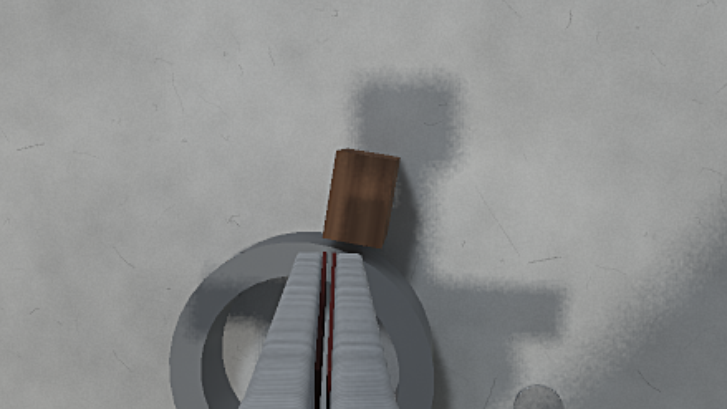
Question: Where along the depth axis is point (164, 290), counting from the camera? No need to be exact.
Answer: 10 inches

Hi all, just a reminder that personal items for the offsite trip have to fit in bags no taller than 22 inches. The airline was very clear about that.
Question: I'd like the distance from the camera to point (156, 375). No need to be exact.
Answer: 10 inches

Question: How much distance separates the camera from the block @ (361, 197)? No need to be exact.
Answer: 8 inches

